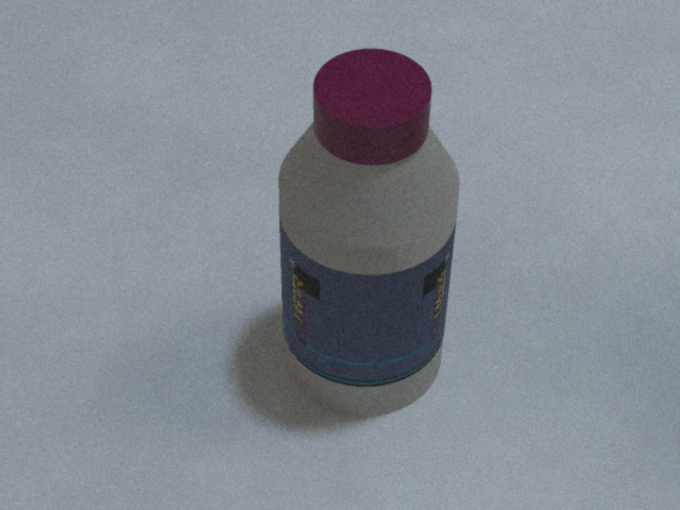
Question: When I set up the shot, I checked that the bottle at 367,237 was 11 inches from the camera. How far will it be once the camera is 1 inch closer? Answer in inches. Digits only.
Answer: 10

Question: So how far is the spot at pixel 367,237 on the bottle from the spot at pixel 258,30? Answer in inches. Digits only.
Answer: 6.1

